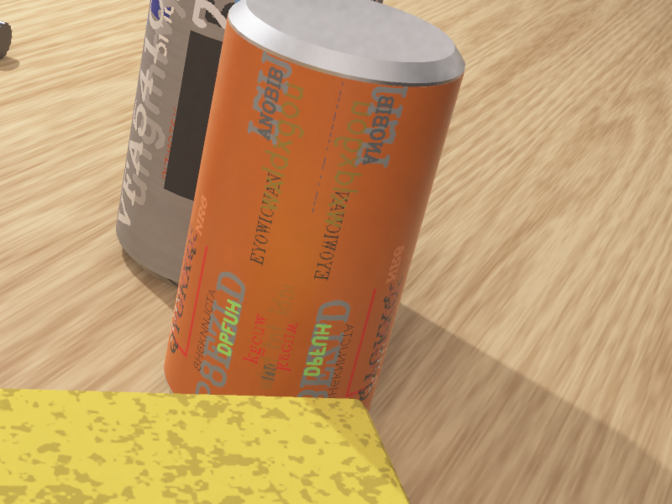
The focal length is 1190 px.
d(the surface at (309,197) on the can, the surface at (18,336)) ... 120 millimeters
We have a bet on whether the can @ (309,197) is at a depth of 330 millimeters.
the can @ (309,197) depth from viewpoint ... 309 millimeters
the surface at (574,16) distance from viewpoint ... 933 millimeters
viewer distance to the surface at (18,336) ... 372 millimeters
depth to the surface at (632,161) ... 652 millimeters
